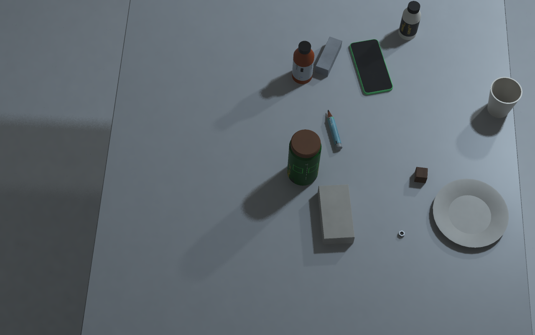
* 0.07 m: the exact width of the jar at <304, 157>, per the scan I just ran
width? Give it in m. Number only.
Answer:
0.07
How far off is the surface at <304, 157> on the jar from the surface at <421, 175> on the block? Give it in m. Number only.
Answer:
0.3
